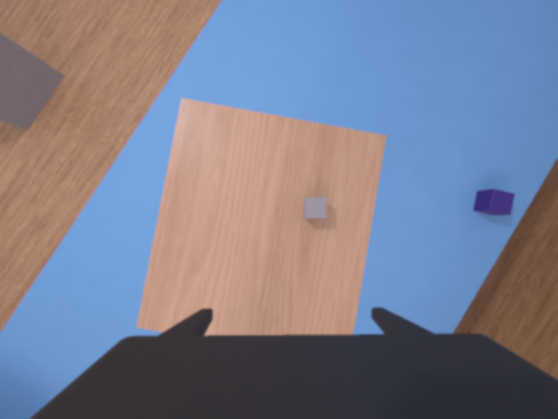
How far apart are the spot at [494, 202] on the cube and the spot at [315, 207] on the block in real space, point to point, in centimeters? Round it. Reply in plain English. I'd say 32 cm.
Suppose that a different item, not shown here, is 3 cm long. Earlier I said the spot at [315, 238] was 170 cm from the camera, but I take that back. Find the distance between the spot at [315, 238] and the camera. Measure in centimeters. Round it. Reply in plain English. The camera is 48 cm from the spot at [315, 238].
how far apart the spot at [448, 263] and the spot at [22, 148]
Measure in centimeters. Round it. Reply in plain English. They're about 196 cm apart.
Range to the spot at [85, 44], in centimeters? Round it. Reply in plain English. The spot at [85, 44] sits about 137 cm away.
